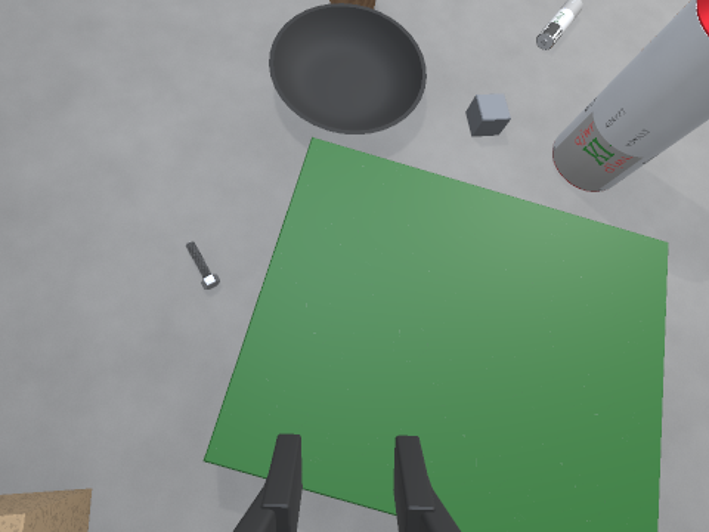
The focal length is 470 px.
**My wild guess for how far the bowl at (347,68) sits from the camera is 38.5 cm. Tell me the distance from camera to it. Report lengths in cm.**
About 34.1 cm

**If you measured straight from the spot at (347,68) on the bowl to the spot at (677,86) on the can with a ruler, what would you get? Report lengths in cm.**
About 20.2 cm

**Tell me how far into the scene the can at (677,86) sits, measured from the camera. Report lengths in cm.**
About 24.4 cm

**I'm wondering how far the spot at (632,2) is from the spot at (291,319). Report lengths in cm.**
About 40.5 cm

